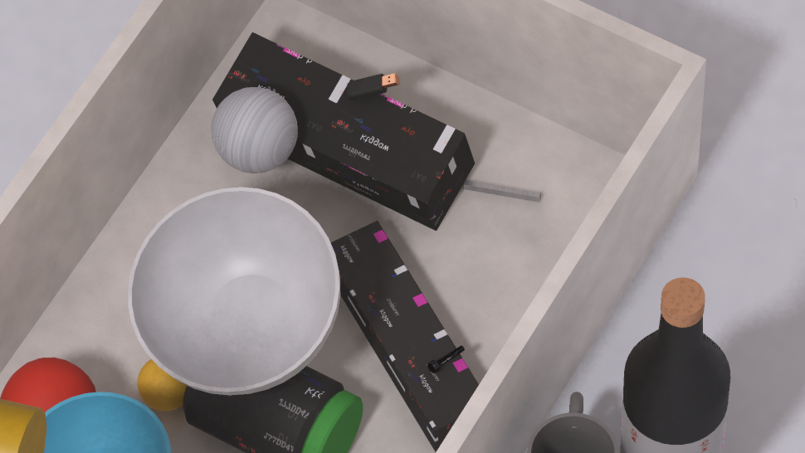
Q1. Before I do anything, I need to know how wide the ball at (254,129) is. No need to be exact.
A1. about 7 centimetres

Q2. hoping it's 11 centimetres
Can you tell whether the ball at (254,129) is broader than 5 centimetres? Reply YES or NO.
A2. YES

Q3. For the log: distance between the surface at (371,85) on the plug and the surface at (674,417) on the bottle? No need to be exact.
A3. about 42 centimetres

